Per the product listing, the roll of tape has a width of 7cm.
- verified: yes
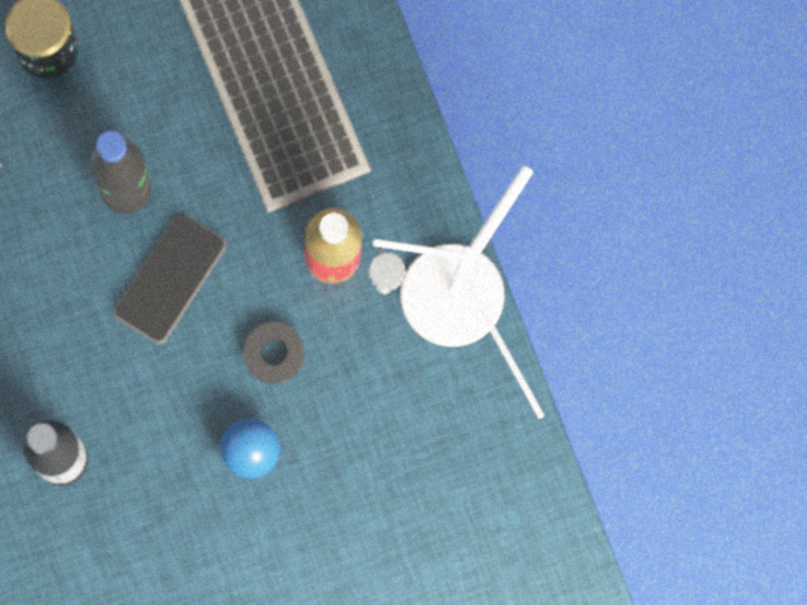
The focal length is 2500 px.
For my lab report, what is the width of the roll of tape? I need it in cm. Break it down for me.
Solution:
Actual span = 7.0 cm (from the question)
No estimate is needed, so the answer is 7.0 cm.
